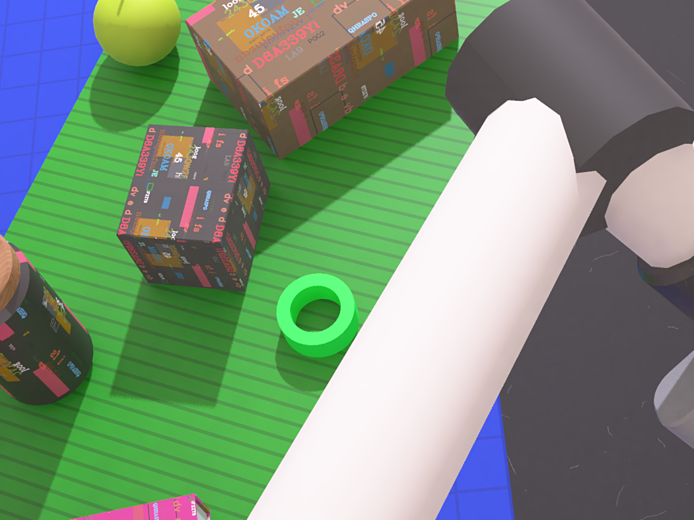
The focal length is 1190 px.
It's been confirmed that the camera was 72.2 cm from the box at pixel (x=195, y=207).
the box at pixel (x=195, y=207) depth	72.2 cm
